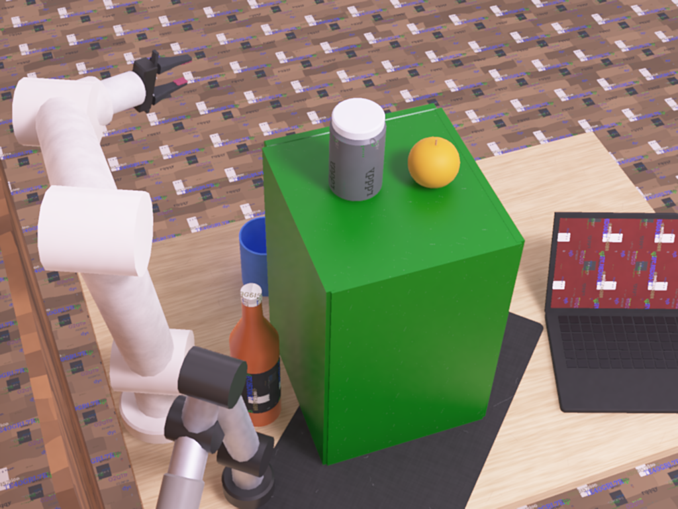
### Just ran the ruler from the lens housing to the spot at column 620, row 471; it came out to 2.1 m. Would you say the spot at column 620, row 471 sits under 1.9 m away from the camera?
no

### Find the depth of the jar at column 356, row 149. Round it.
1.7 m

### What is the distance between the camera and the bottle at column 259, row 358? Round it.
1.9 m

